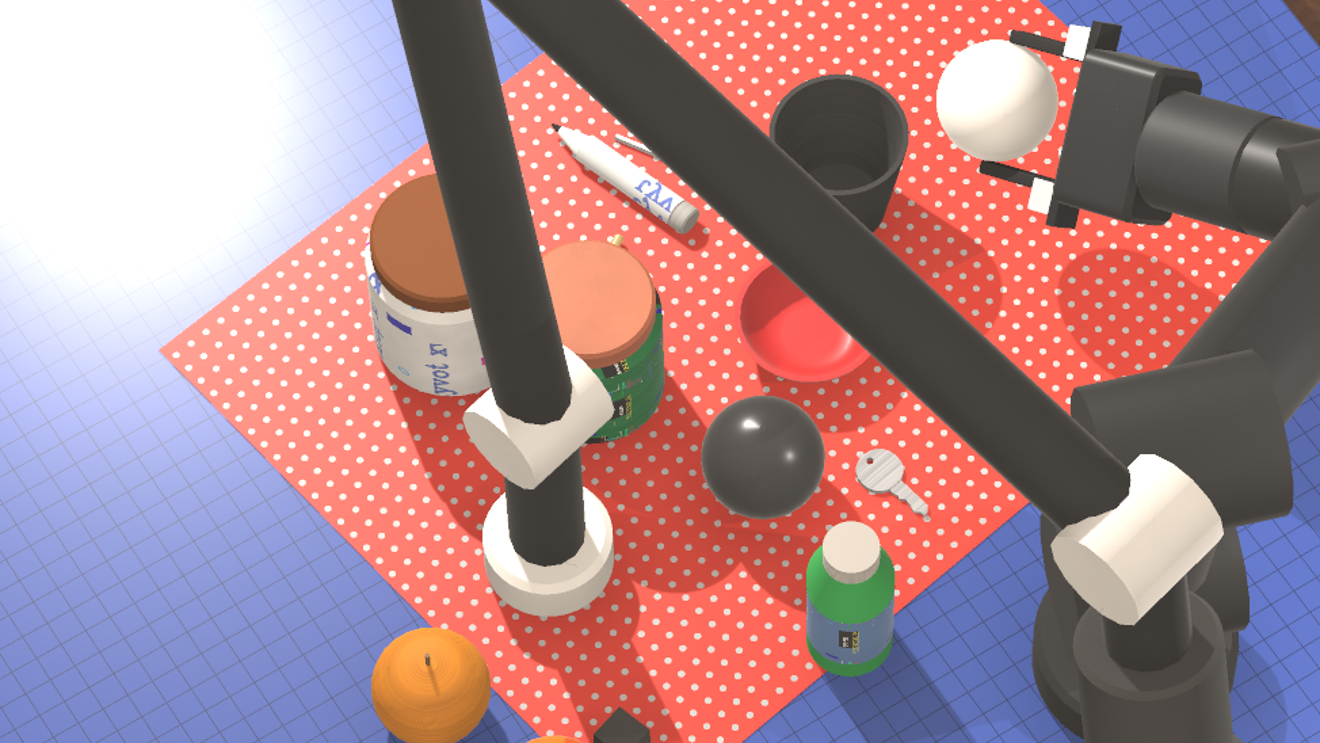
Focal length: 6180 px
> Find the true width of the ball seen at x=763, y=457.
7 centimeters
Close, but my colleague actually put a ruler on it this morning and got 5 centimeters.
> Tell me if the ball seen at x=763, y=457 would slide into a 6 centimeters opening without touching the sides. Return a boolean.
true
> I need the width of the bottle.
3 centimeters
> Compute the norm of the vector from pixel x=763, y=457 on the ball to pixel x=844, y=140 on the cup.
17 centimeters
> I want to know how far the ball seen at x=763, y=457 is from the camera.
249 centimeters
